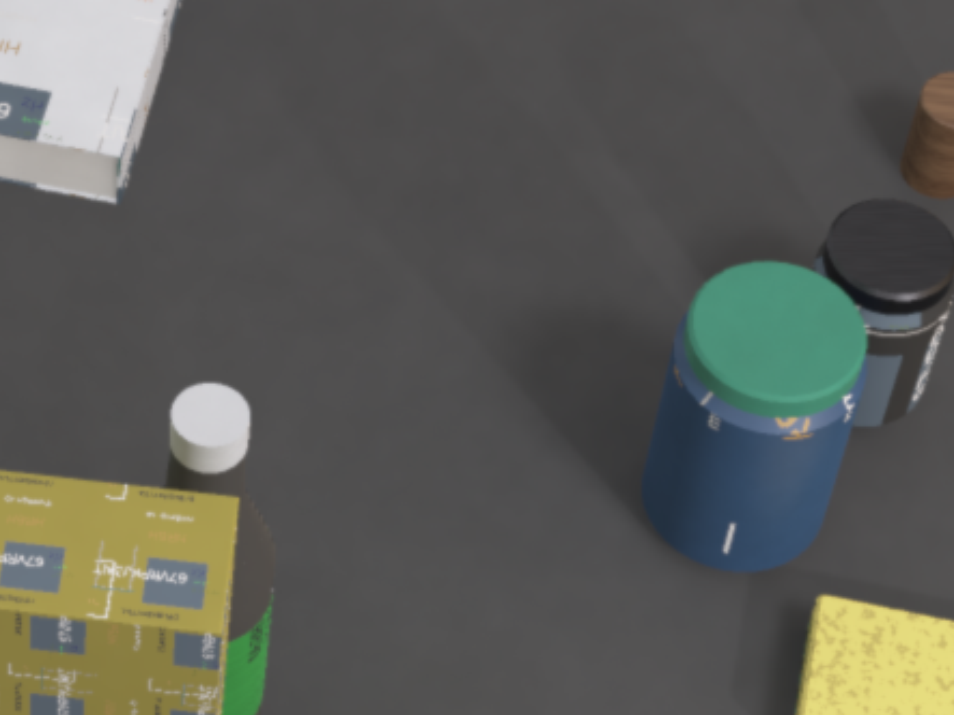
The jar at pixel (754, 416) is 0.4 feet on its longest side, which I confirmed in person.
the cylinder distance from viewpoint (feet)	4.8
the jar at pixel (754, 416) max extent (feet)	0.4
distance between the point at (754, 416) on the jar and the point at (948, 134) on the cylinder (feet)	0.7
